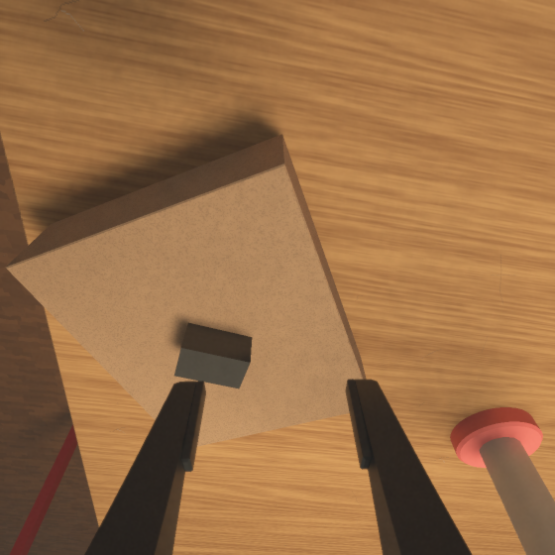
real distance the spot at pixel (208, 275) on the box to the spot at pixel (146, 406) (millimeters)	143
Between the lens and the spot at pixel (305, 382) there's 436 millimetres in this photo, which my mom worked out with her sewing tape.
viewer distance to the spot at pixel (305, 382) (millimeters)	436
